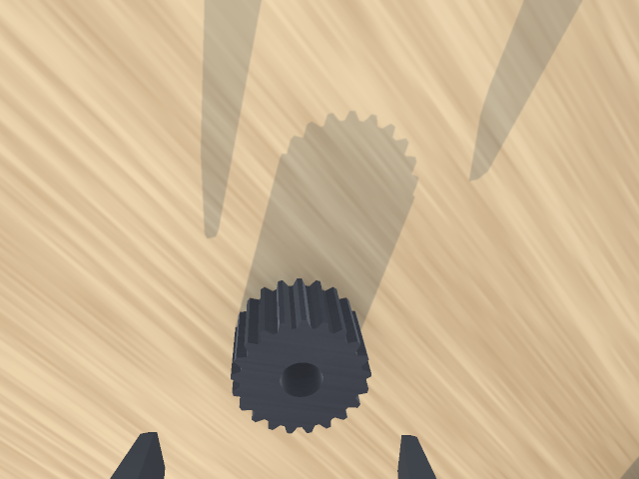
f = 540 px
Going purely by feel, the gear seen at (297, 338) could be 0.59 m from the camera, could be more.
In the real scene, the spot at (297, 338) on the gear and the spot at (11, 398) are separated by 0.08 m, point to point.
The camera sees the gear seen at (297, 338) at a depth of 0.12 m.
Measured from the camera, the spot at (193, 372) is 0.14 m away.
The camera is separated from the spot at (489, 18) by 0.11 m.
